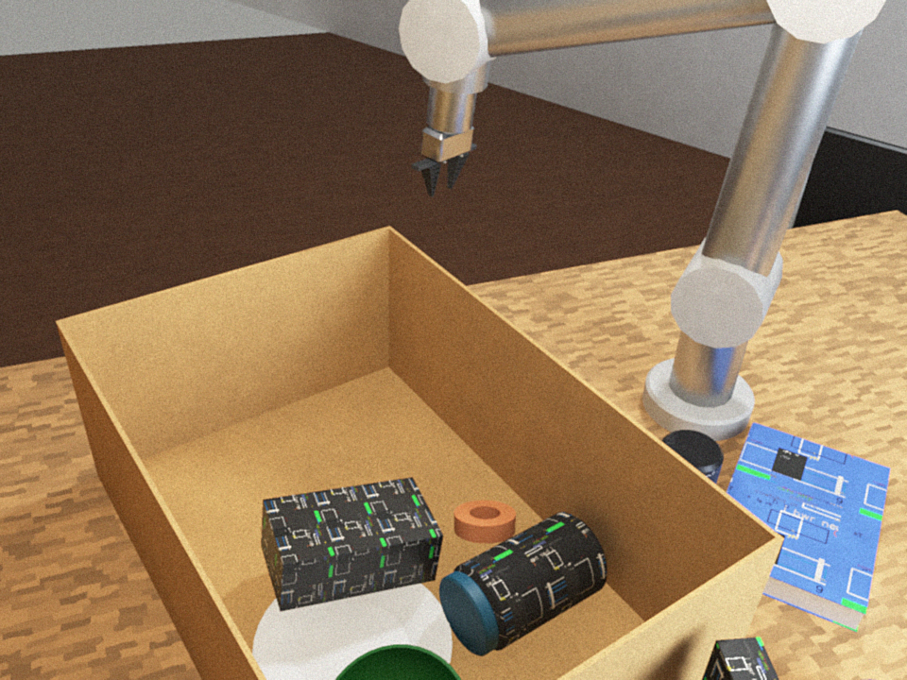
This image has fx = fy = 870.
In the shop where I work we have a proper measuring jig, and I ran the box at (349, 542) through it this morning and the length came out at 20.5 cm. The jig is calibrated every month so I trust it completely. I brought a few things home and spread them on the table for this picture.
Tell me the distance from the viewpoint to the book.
It's 115 cm away.

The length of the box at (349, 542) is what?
20.5 cm end to end.

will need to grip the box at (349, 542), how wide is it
12.8 cm

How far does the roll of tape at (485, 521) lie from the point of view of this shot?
103.6 cm.

